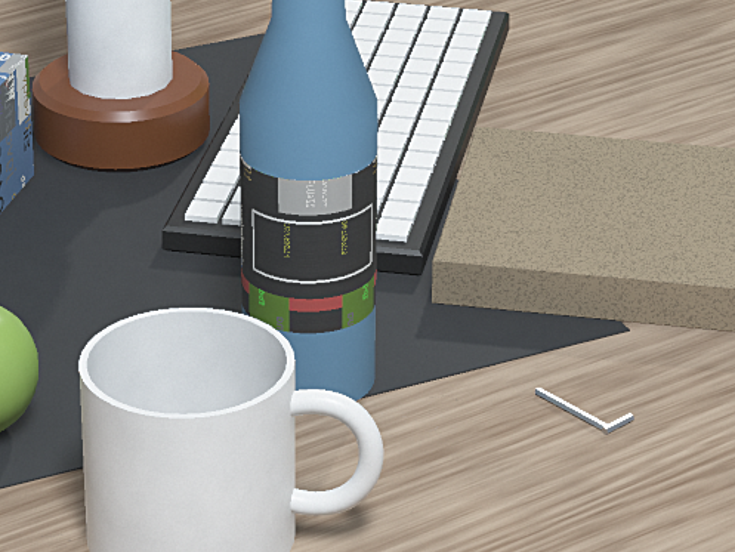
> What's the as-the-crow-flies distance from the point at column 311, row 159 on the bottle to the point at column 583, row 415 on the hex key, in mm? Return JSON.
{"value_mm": 172}
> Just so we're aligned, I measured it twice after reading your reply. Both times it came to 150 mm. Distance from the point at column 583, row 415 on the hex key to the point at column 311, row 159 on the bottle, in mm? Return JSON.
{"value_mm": 150}
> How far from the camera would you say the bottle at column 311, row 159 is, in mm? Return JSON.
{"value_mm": 998}
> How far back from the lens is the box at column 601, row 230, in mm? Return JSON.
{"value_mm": 1139}
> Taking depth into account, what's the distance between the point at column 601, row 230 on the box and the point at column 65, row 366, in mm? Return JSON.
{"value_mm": 233}
